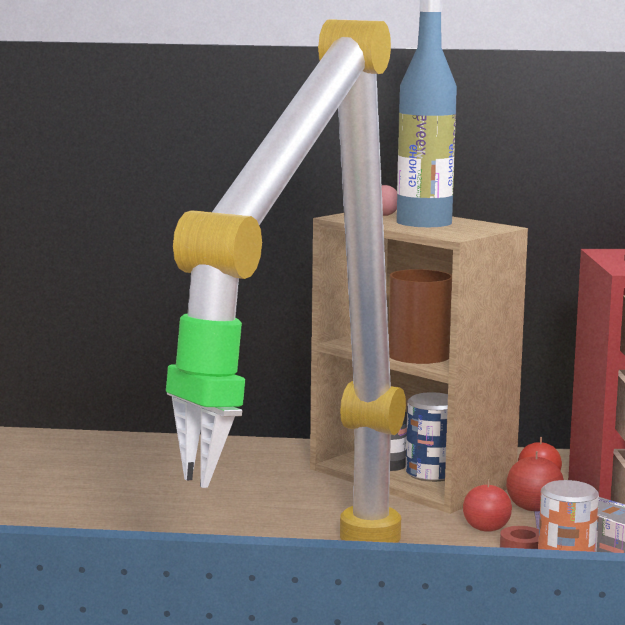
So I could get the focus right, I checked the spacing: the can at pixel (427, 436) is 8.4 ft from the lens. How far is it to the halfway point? 4.2 ft.
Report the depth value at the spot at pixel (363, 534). 7.6 ft.
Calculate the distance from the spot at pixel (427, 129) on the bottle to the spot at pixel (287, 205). 1.9 ft.
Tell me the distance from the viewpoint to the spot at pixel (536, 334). 9.8 ft.
